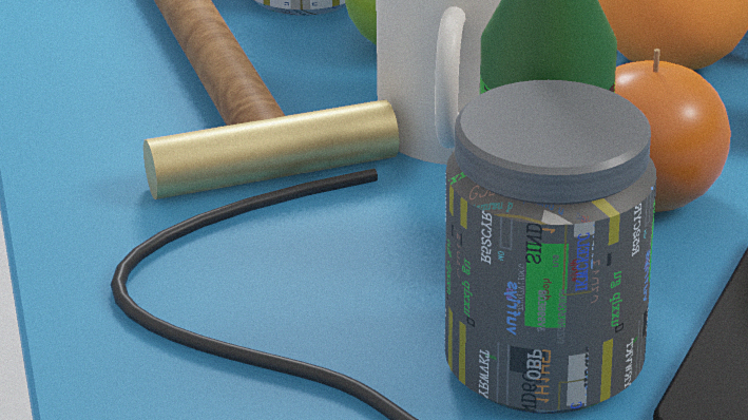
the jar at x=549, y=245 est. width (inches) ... 2.9
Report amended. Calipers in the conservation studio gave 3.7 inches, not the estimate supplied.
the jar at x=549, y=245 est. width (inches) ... 3.7
